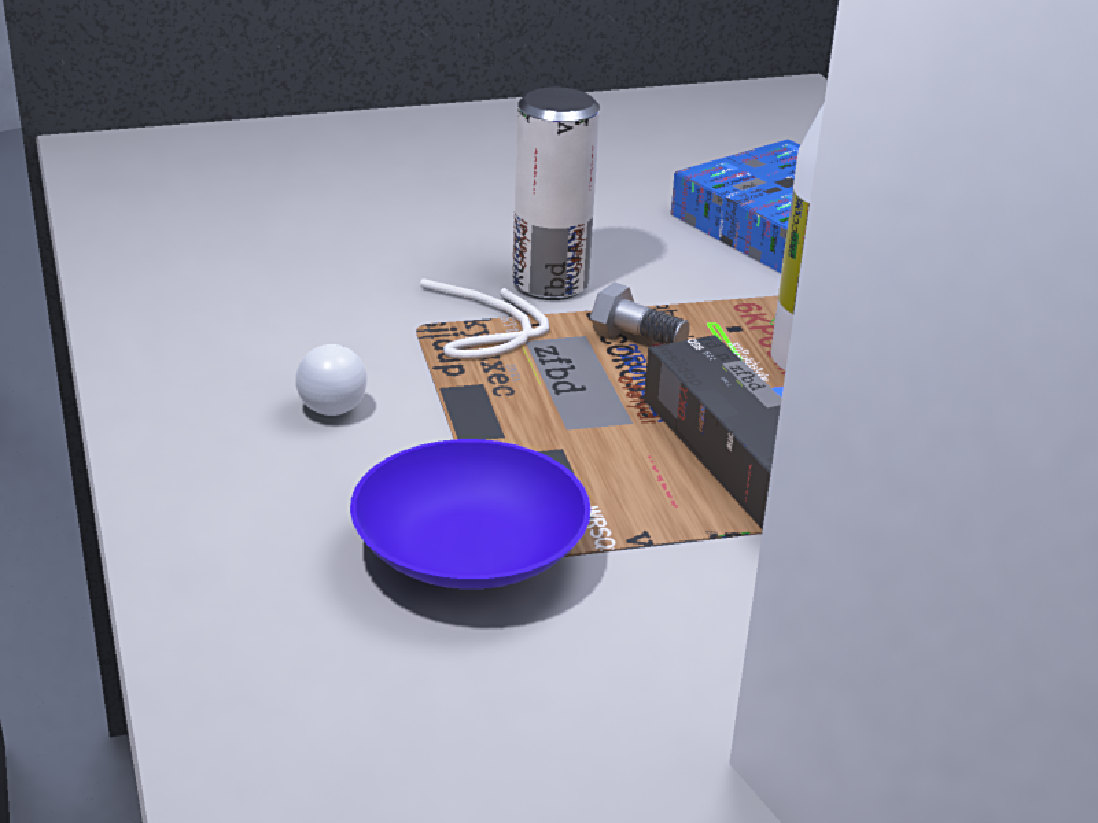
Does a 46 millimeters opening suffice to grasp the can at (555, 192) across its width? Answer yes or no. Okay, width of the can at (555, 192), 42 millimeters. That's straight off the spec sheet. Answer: yes
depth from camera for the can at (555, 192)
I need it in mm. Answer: about 822 millimeters
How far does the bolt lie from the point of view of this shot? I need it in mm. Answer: about 809 millimeters
